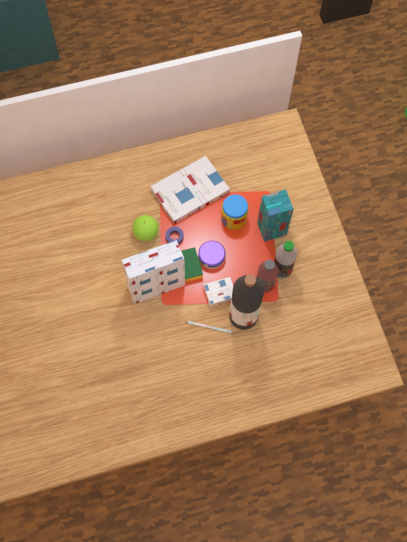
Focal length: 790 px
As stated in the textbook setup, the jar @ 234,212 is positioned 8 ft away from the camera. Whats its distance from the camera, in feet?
8
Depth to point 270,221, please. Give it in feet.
7.8
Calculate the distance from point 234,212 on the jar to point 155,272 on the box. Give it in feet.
1.2
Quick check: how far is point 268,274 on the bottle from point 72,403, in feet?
2.3
